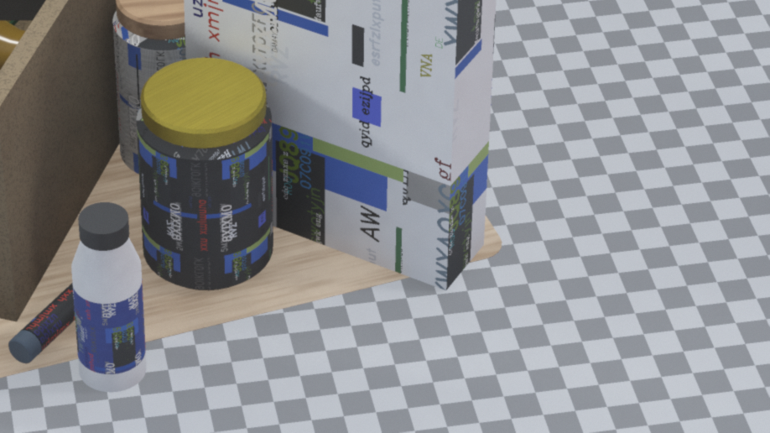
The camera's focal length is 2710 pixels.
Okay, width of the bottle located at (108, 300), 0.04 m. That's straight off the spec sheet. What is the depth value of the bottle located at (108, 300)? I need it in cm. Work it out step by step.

Actual size = 4.0 cm (given)
Opposite edges: (74, 299), (142, 294)
Apparent size = sqrt((142 - 74)**2 + (299 - 294)**2) = 68 px
Distance = focal length * actual size / apparent size = 2710 * 4.0 / 68 = 159.4 cm
